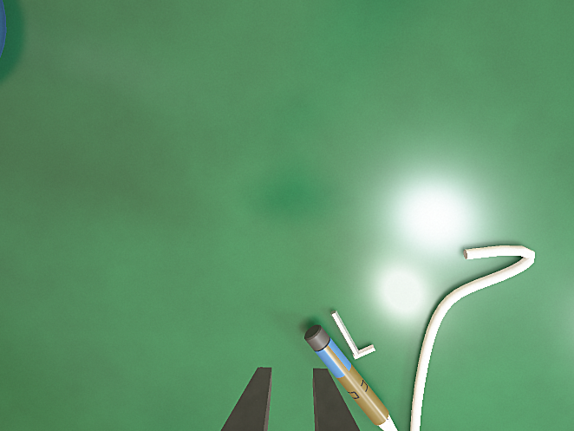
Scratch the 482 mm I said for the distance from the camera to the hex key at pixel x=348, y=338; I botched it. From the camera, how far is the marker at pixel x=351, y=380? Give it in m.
Roughly 0.267 m.

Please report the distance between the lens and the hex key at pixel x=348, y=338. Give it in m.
Estimated at 0.27 m.

